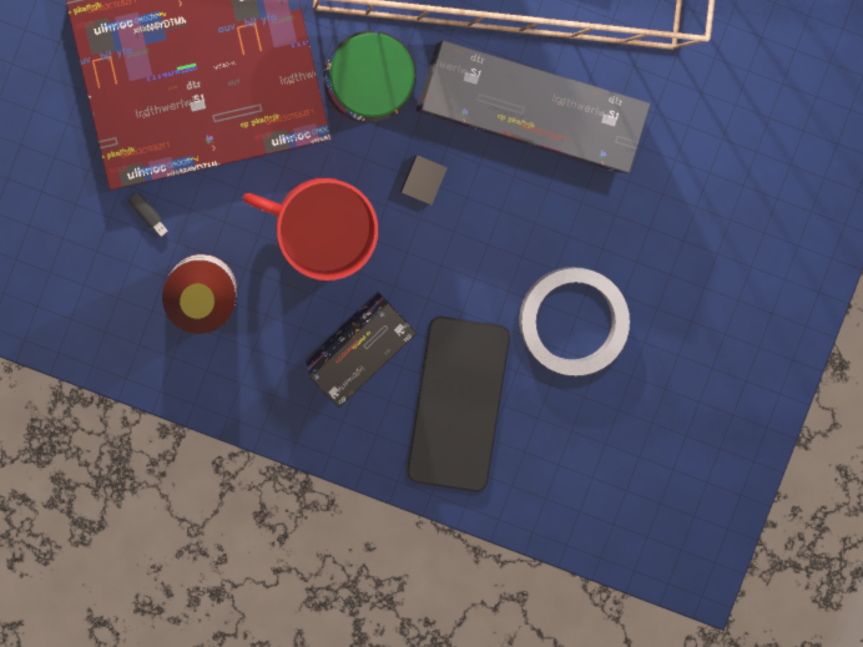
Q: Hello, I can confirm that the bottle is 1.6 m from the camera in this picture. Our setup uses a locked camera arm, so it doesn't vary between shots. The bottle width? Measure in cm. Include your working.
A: Distance = 160.0 cm (as stated)
Opposite edges: (162, 294), (236, 294)
Size in the image = 236 − 162 = 74 px
Focal length ≈ 2310 px
Actual size = distance × size in the image ÷ focal length = 160.0 × 74 ÷ 2310 = 5.1 cm
